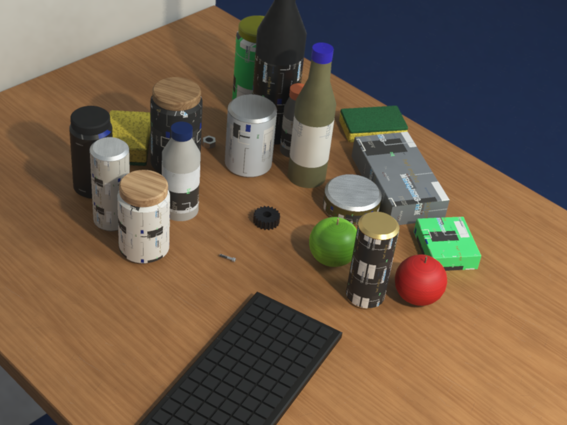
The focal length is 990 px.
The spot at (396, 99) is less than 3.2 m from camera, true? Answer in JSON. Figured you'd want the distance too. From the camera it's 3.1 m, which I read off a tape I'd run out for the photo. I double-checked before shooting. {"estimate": true}
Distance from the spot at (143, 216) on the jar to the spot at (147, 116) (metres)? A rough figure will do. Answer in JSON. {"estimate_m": 0.3}
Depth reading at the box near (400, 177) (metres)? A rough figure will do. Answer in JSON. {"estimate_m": 1.4}
